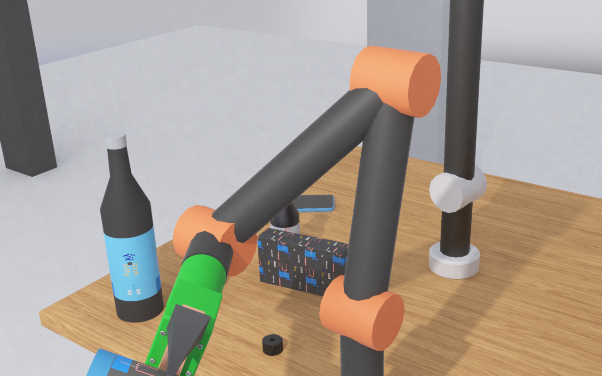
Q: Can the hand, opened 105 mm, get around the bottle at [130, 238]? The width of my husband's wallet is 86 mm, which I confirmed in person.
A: Yep.
